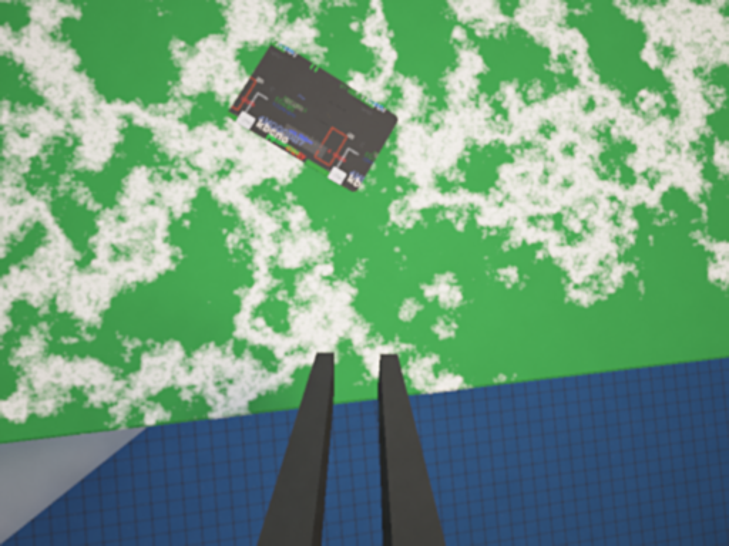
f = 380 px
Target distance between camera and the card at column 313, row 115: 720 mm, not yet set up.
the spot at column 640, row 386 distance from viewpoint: 1137 mm
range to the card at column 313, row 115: 220 mm
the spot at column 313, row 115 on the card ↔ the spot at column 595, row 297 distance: 206 mm
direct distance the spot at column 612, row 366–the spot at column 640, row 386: 1161 mm
